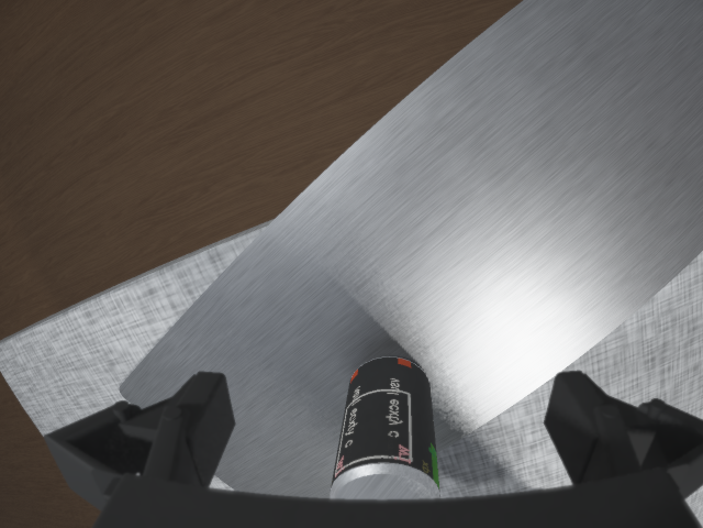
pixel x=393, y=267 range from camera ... 303 mm.
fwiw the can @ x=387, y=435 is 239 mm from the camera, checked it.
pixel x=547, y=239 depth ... 284 mm.
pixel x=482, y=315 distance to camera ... 308 mm.
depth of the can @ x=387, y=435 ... 239 mm.
